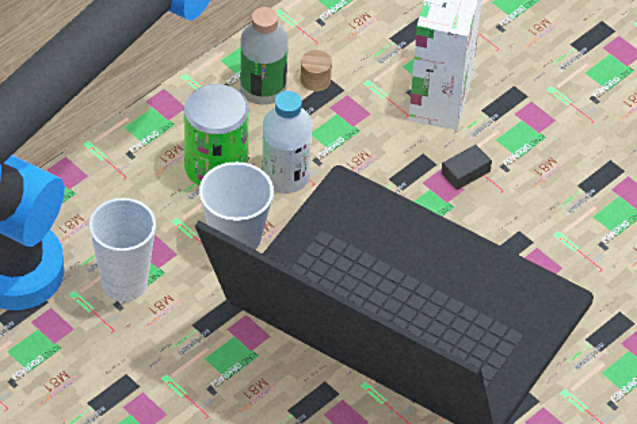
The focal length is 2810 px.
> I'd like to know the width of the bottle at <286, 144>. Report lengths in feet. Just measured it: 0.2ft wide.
0.2ft.
